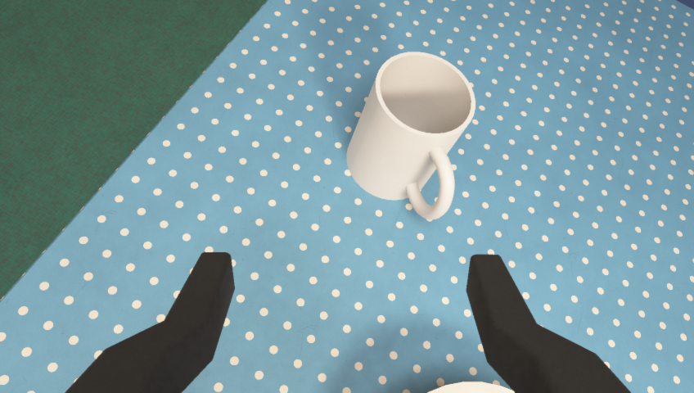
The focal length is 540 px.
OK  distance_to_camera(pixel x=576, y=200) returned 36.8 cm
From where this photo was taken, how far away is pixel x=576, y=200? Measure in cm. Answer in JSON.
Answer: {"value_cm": 36.8}
